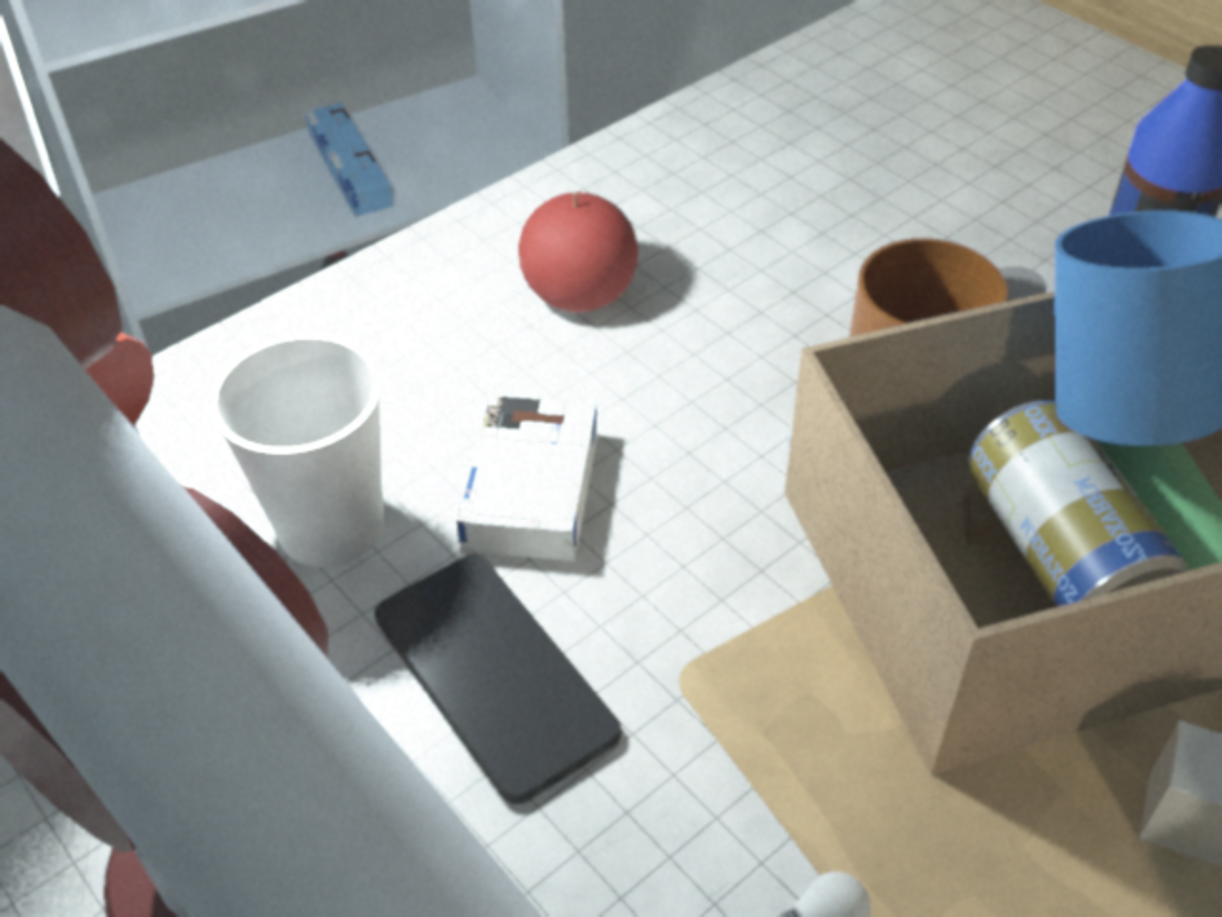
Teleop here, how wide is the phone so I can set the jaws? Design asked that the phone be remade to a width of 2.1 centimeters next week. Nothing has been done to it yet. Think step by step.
Depth ≈ 72.6 cm
Edge pixels: (443, 713), (550, 636)
Span in the image = sqrt((550 - 443)^2 + (713 - 636)^2) = 132 px
Focal length ≈ 1350 px
True span = depth * span in the image / focal length = 72.6 * 132 / 1350 = 7.1 cm
